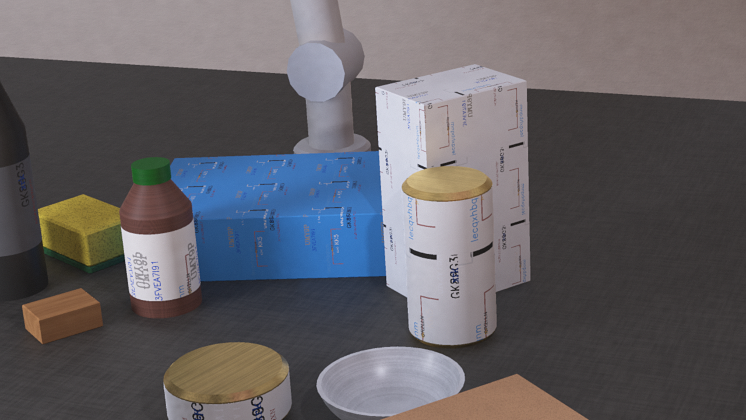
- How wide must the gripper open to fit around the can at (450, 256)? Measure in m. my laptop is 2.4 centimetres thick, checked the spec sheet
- 0.065 m.
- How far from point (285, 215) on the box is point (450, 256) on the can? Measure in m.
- 0.198 m.
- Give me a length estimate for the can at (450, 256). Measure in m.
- 0.133 m.
